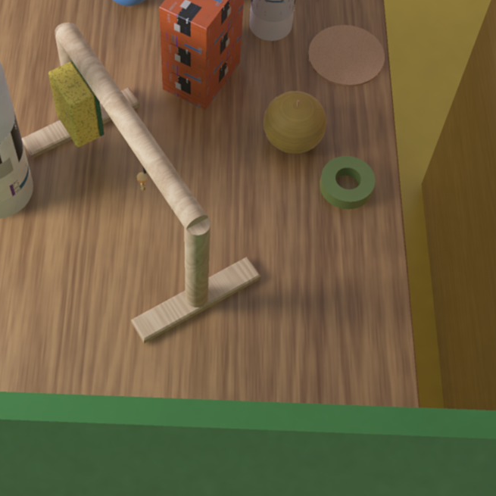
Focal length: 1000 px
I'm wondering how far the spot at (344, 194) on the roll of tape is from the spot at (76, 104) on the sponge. 35.1cm
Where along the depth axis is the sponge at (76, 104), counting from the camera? I'd say 115.1cm.
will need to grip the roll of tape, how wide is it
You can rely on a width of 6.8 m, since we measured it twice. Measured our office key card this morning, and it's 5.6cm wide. Roughly 6.8cm. The 6.8 m figure must have the wrong number or unit.
